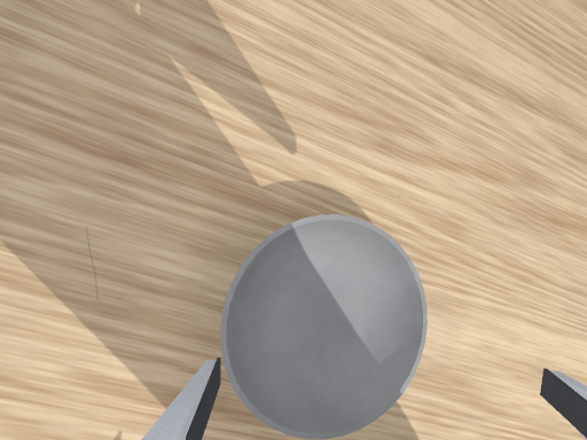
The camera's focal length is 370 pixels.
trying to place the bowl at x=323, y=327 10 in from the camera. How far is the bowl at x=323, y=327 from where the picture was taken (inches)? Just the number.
9.1
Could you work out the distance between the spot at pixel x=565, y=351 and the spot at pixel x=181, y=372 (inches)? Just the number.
11.5
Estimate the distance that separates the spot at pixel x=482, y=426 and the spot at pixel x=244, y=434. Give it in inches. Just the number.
6.8
